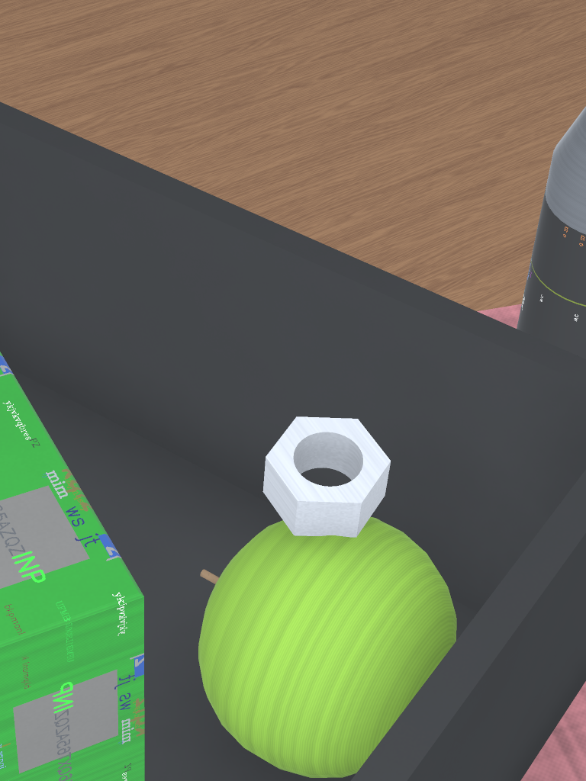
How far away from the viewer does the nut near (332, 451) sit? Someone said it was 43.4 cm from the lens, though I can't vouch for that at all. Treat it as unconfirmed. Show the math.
Actual span ≈ 3.6 cm
Edges: (264, 475), (387, 479)
Span in pixels = sqrt((387 - 264)^2 + (479 - 475)^2) = 123 px
Focal length ≈ 1560 px
Depth = focal length * actual span / span in pixels = 1560 * 3.6 / 123 = 45.7 cm
